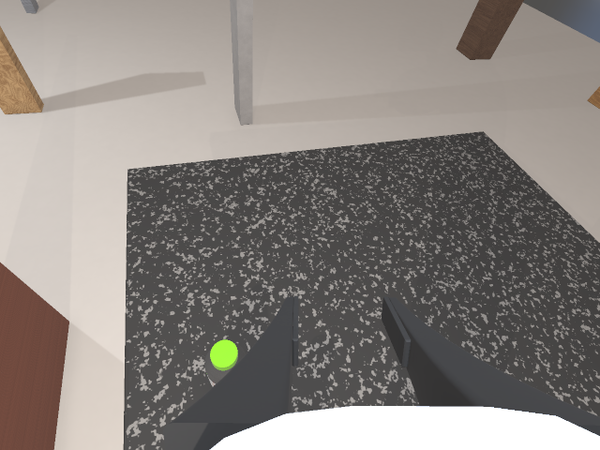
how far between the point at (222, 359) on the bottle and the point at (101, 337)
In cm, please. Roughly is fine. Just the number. 90
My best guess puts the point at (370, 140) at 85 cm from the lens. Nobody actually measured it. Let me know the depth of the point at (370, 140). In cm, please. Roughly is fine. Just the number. 188
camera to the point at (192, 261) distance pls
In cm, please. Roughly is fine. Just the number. 54
